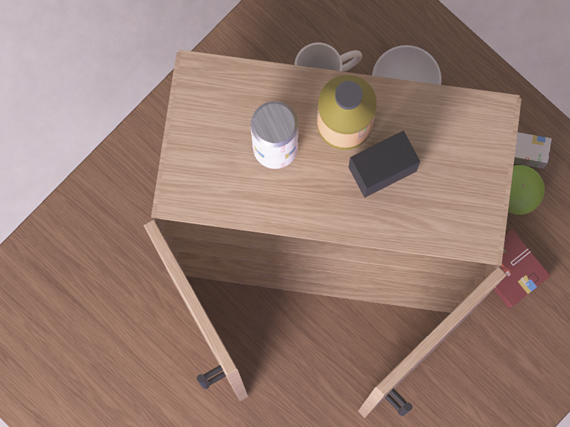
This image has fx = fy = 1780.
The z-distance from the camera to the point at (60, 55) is 3.64 meters.
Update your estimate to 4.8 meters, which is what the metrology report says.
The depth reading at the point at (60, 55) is 4.8 meters.
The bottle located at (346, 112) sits 2.61 meters from the camera.
